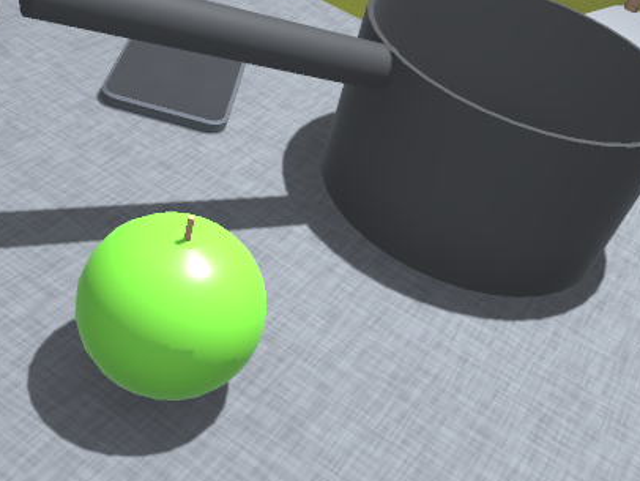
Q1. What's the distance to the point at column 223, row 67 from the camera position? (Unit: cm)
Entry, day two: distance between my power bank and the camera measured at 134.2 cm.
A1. 54.4 centimeters

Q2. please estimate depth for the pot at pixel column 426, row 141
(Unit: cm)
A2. 41.4 centimeters

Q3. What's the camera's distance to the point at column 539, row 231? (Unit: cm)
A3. 42.7 centimeters

